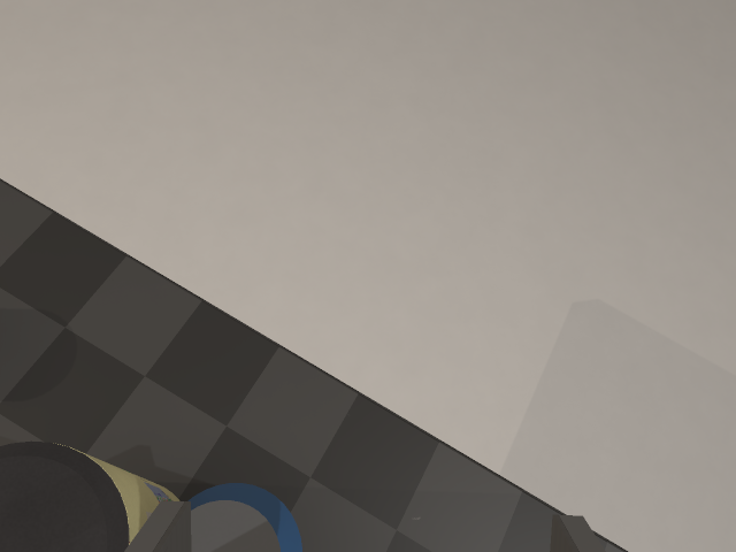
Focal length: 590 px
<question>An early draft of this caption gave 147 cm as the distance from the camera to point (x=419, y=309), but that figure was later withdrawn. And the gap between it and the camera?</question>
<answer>117 cm</answer>
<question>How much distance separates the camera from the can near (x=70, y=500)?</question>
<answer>14 cm</answer>
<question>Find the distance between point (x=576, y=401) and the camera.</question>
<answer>115 cm</answer>
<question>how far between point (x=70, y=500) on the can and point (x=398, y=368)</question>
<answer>99 cm</answer>
